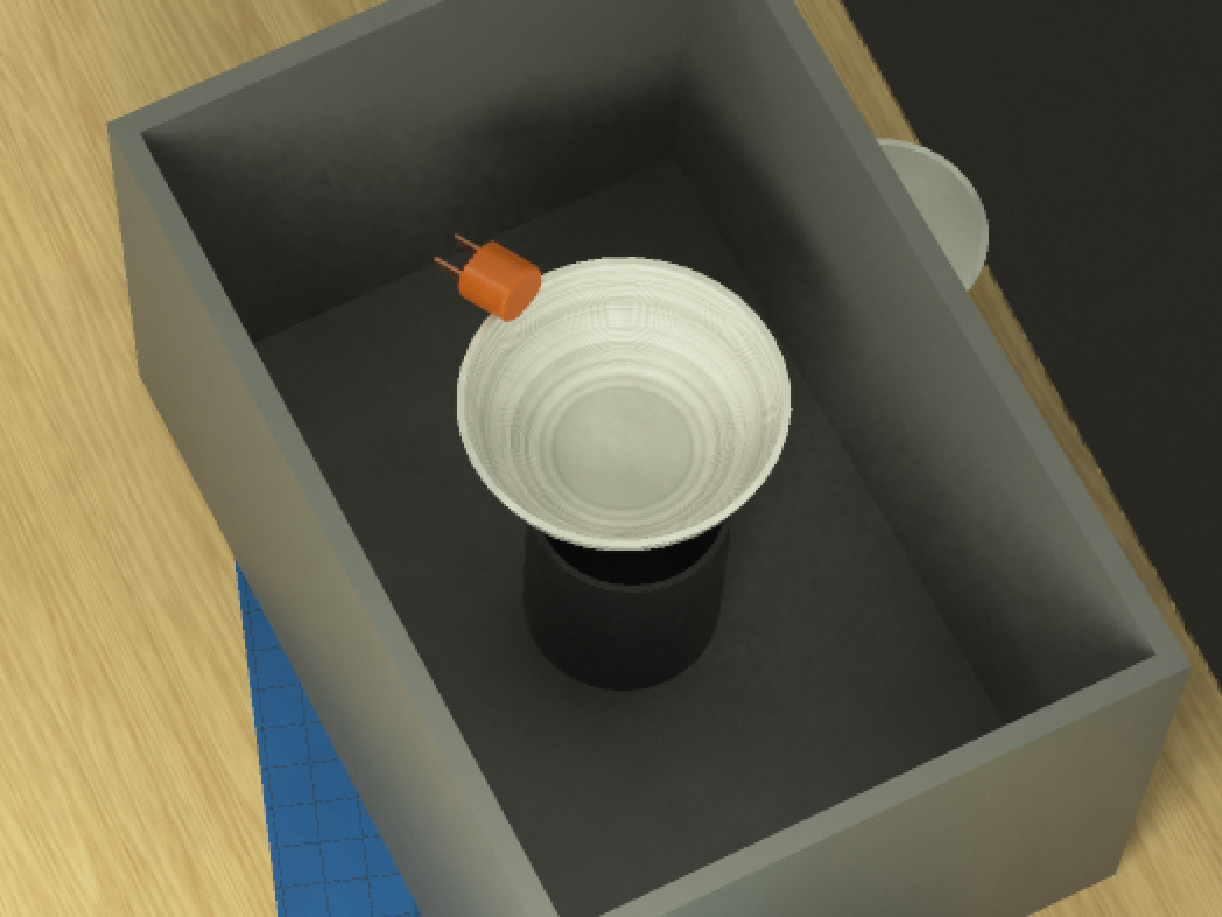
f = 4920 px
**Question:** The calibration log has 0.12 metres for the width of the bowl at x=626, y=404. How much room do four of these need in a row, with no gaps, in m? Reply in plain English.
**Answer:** That comes to 0.48 metres.

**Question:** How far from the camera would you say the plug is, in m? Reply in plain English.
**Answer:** Depth: 1.86 metres.

